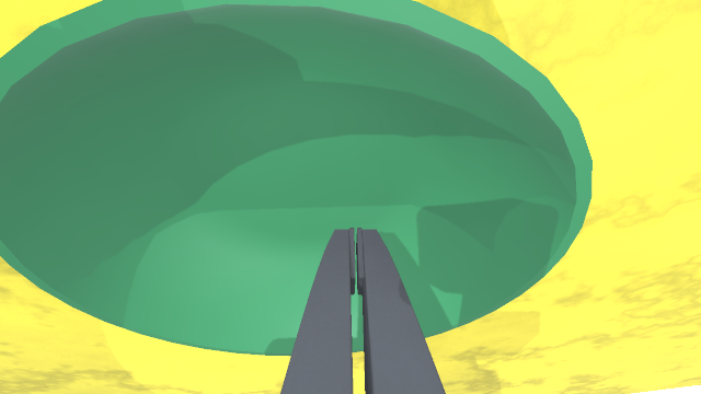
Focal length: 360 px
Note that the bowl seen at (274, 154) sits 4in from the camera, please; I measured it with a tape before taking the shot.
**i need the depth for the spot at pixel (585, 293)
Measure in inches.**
7.6

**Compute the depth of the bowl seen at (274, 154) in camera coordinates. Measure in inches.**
4

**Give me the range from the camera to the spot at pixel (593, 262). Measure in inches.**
6.6

